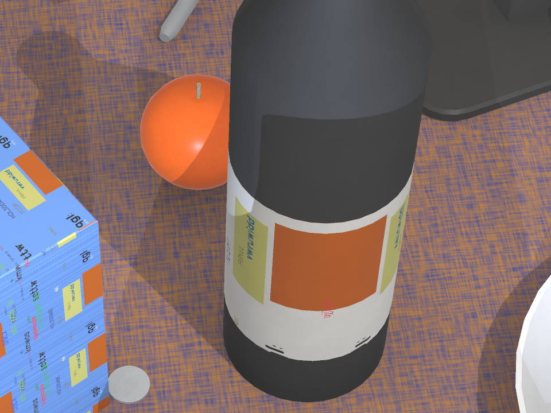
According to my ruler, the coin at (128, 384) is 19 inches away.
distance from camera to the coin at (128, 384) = 19 inches
